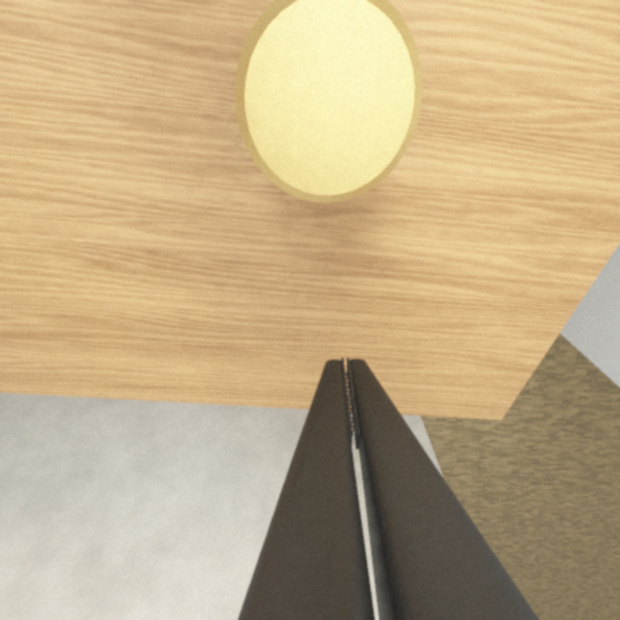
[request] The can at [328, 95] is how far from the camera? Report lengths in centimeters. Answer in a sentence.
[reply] Measured from the camera, the can at [328, 95] is 10.8 cm away.
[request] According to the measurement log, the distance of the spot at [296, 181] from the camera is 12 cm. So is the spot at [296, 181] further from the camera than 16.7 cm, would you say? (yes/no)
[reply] no
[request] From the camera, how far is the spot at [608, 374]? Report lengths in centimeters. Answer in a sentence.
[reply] In camera coordinates, the spot at [608, 374] has a depth of 49.9 cm.
